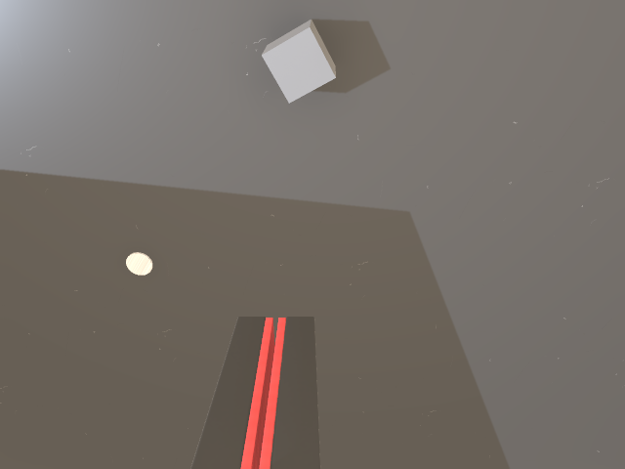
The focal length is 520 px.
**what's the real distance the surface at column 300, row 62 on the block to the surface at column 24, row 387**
404 mm

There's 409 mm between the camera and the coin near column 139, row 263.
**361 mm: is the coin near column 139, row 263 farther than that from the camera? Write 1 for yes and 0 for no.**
1

